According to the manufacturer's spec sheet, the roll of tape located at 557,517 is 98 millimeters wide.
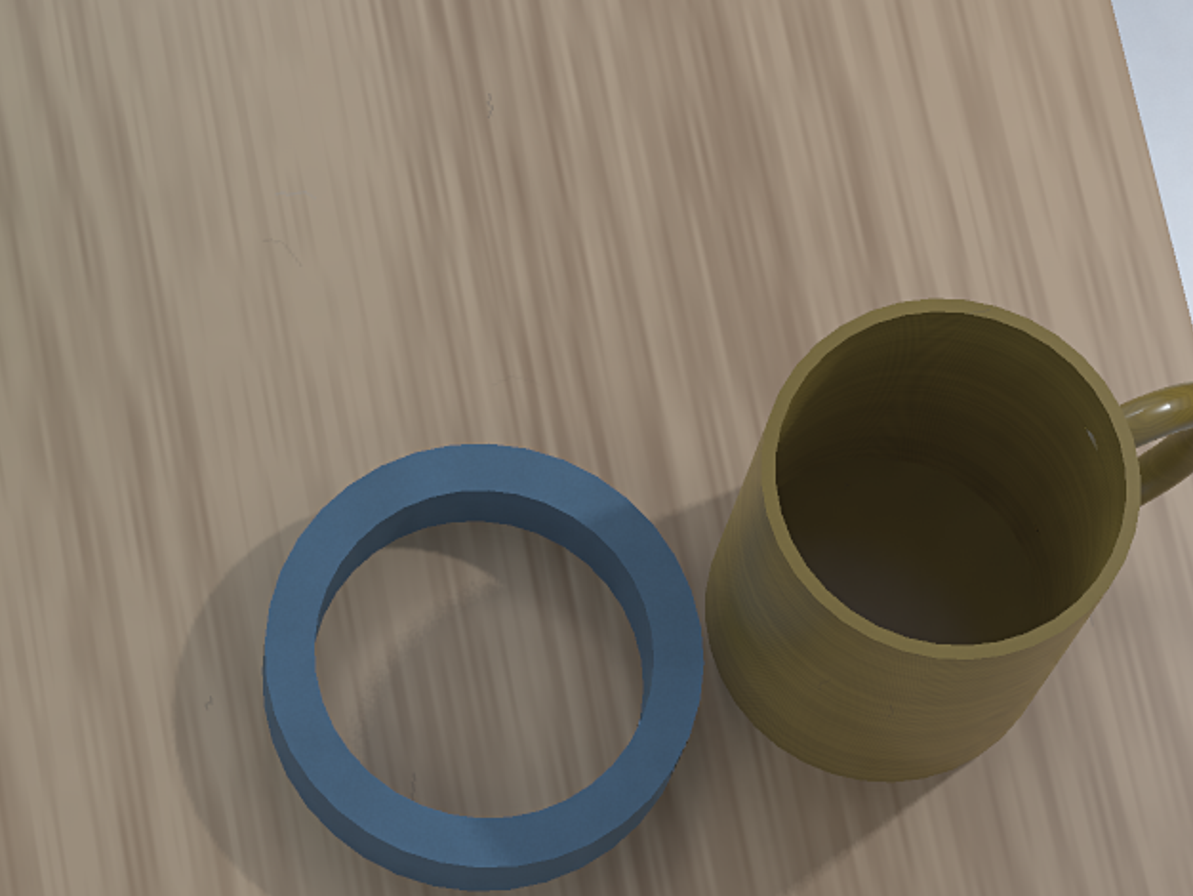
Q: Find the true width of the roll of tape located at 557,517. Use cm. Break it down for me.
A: Real size = 9.8 cm (as stated)
So the width is 9.8 cm.
